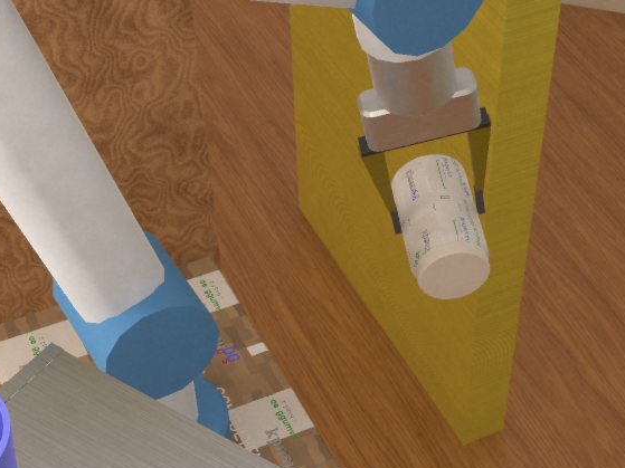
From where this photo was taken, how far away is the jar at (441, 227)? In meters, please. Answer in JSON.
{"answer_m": 1.22}
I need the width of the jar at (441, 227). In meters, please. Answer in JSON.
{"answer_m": 0.07}
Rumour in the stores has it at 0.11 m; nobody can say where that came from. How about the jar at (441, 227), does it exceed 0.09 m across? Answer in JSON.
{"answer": false}
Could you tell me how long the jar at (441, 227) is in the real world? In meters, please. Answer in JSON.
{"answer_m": 0.14}
